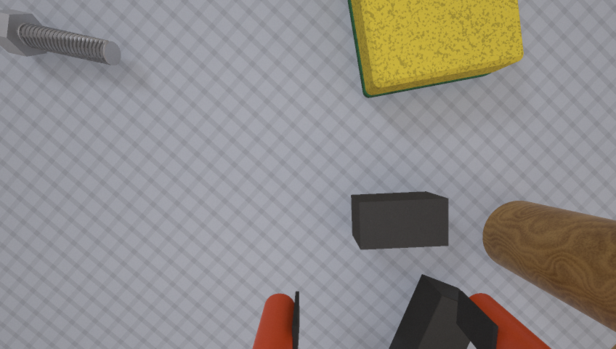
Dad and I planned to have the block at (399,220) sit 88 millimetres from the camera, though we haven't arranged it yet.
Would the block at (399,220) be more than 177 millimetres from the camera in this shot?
No.

